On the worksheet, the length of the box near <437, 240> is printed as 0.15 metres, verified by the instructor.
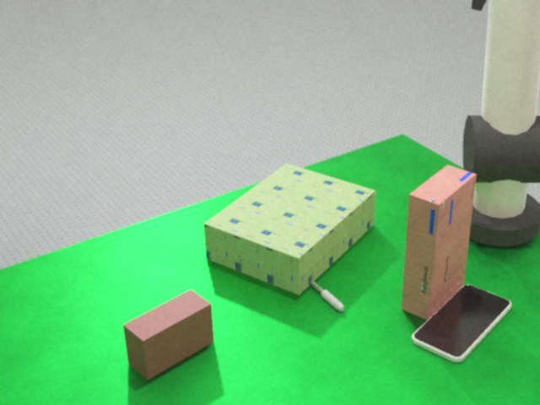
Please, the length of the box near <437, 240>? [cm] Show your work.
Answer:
Real size = 15.0 cm (from the question)
There's nothing to calculate: the length is 15.0 cm.
